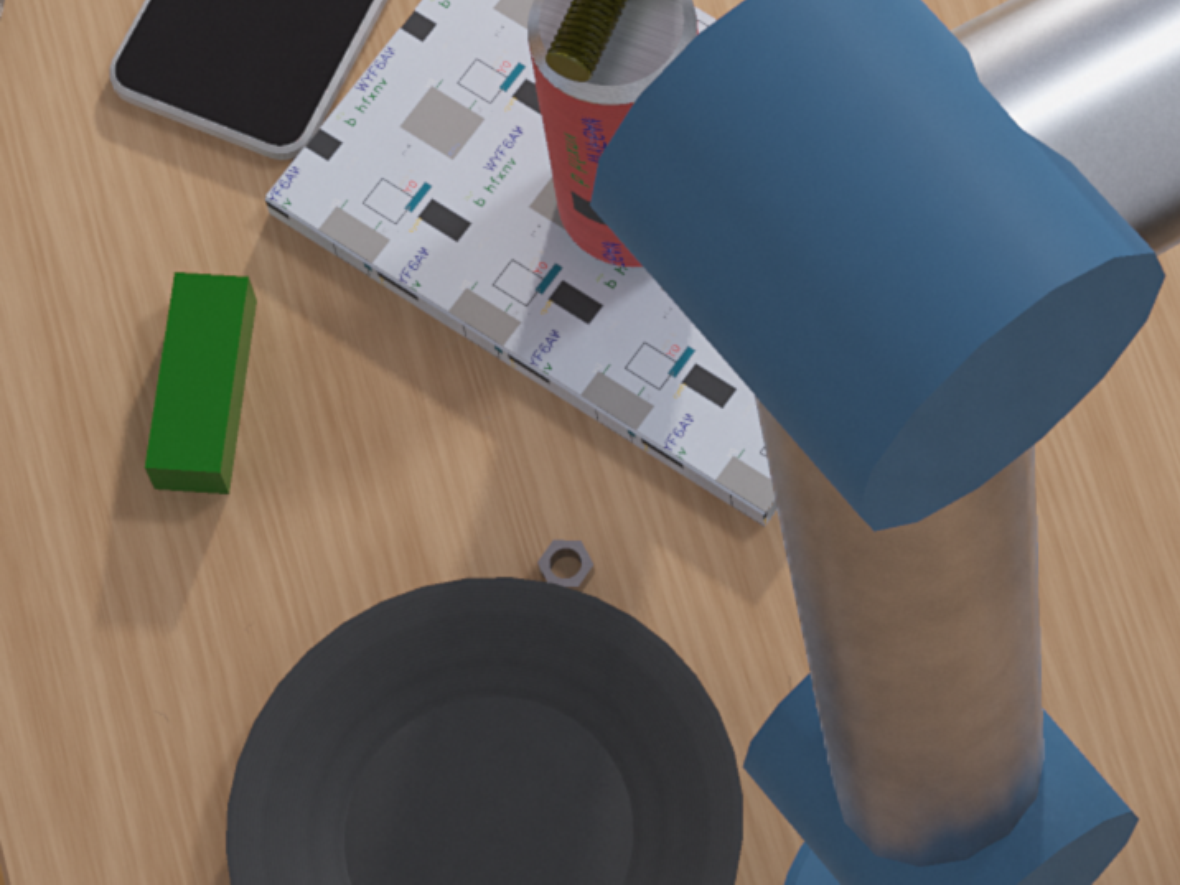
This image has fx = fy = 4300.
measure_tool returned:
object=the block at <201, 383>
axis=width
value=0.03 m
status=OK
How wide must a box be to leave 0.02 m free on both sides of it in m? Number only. 0.07
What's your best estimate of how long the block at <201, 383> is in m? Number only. 0.08
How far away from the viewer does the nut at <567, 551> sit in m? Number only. 1.51
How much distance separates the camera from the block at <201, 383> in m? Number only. 1.52
